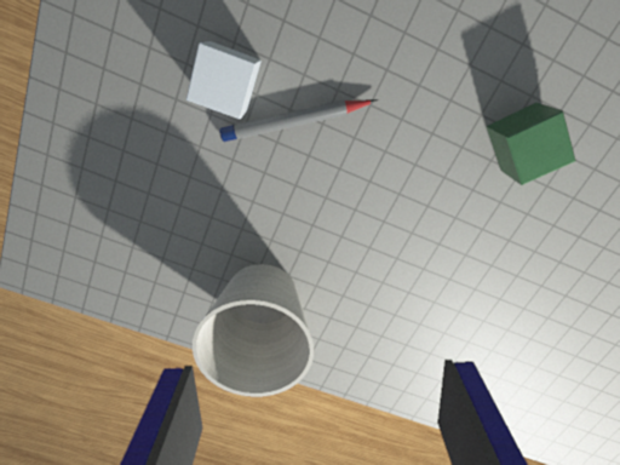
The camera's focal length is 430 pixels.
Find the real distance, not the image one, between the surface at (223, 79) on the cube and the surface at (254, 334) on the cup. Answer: 216 mm
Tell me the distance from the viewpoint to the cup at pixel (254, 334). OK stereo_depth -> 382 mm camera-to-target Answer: 382 mm
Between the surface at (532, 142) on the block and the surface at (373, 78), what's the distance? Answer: 117 mm
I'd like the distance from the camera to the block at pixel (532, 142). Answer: 291 mm
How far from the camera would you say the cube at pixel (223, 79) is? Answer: 275 mm
